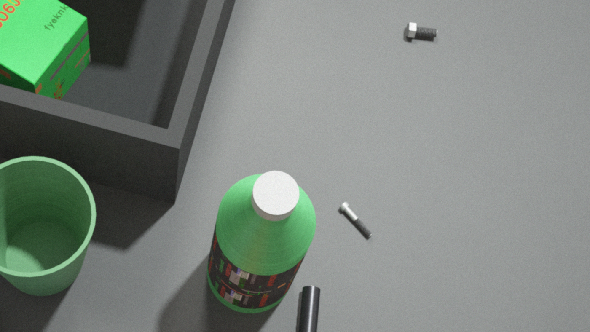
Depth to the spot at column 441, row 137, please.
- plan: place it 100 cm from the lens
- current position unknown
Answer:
The camera sees the spot at column 441, row 137 at a depth of 96 cm.
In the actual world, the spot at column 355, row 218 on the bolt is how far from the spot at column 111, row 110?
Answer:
From the spot at column 355, row 218 on the bolt to the spot at column 111, row 110 it is 22 cm.
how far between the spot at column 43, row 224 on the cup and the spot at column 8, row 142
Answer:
Straight-line distance, the spot at column 43, row 224 on the cup to the spot at column 8, row 142: 7 cm.
